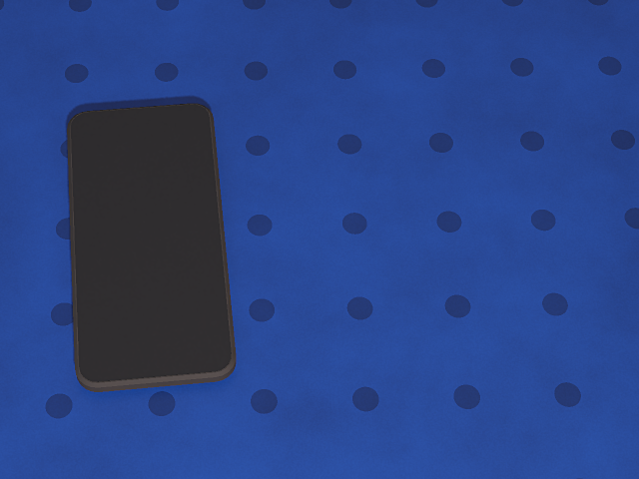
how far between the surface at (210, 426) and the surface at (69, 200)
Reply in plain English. In the real scene, the surface at (210, 426) and the surface at (69, 200) are separated by 13 cm, point to point.
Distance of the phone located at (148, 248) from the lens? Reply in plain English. Along the camera's viewing axis, the phone located at (148, 248) is 64.3 cm out.
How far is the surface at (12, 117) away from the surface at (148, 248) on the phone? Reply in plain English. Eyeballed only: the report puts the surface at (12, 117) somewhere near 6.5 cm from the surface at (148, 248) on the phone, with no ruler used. Measured point to point, the surface at (148, 248) on the phone and the surface at (12, 117) are 10.5 cm apart.
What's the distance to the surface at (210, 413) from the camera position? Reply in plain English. The distance between the lens and the surface at (210, 413) is 61.3 cm.
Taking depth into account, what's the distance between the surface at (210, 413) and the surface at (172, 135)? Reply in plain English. From the surface at (210, 413) to the surface at (172, 135) it is 14.2 cm.
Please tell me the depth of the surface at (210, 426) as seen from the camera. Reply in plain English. The z-distance from the camera to the surface at (210, 426) is 61 cm.
